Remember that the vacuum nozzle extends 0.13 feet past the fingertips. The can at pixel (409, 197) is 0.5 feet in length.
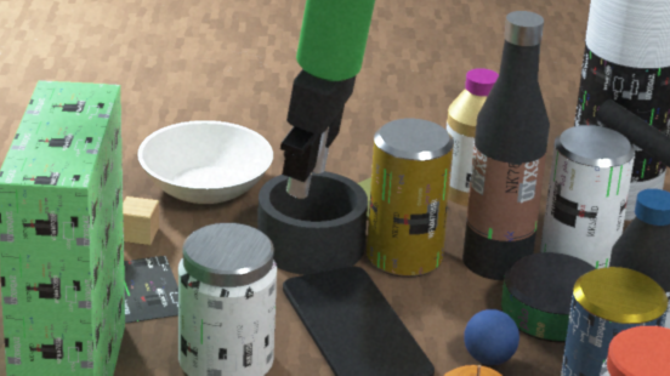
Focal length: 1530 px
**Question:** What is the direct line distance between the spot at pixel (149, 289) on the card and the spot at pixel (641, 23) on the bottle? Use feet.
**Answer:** 1.8 feet.

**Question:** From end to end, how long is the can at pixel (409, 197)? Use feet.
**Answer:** 0.5 feet.

